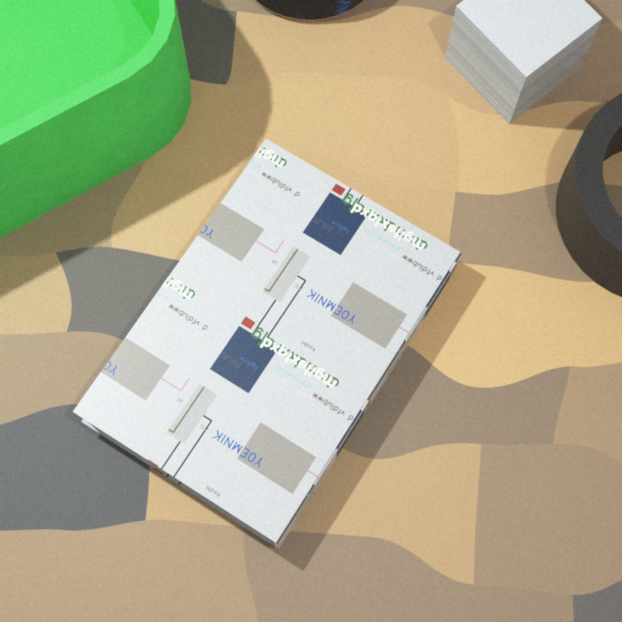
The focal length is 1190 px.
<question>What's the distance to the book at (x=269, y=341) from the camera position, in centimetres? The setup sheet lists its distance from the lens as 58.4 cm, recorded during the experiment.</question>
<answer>58.4 cm</answer>
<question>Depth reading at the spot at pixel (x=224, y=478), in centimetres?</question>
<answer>56.4 cm</answer>
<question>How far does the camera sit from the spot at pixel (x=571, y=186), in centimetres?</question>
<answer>59.4 cm</answer>
